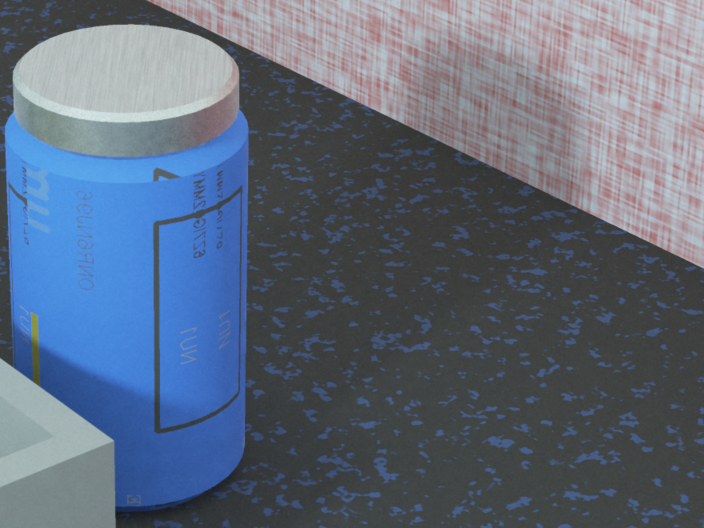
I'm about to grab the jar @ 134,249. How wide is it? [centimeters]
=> The width of the jar @ 134,249 is 7.1 cm.
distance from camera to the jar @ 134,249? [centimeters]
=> The depth of the jar @ 134,249 is 77.2 cm.
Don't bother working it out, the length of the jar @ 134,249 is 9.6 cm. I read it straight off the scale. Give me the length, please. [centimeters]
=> Along its longest axis, the jar @ 134,249 measures 9.6 cm.
